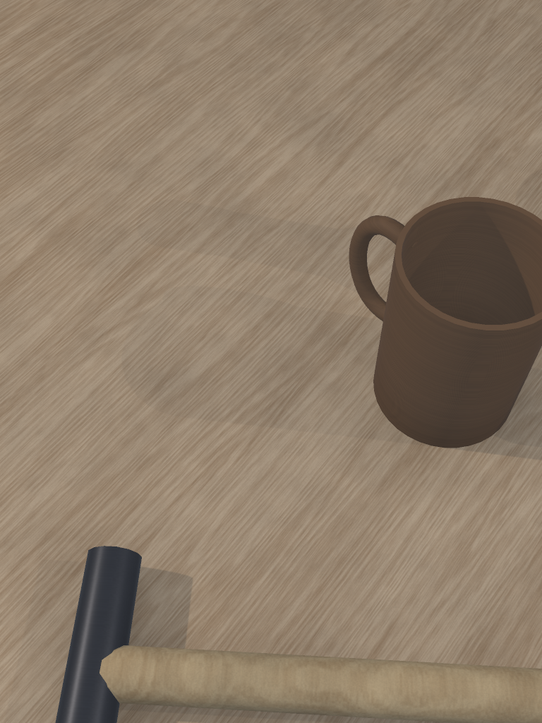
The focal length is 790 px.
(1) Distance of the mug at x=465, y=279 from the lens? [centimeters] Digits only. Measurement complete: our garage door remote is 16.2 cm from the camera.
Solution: 43.3
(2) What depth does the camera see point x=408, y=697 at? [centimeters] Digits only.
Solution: 34.2
